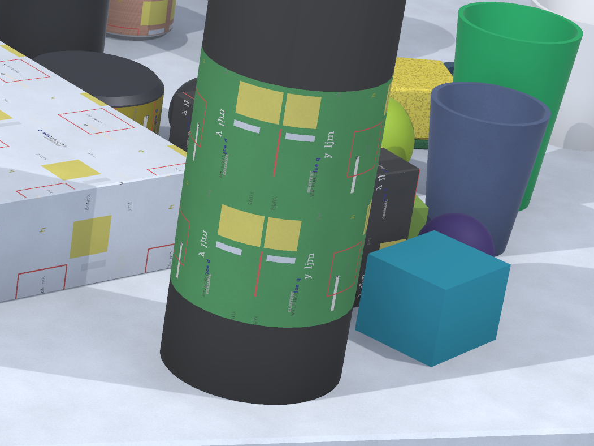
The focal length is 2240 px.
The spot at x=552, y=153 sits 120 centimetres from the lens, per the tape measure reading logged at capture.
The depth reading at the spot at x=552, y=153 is 120 centimetres.
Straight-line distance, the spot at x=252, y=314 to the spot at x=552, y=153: 37 centimetres.
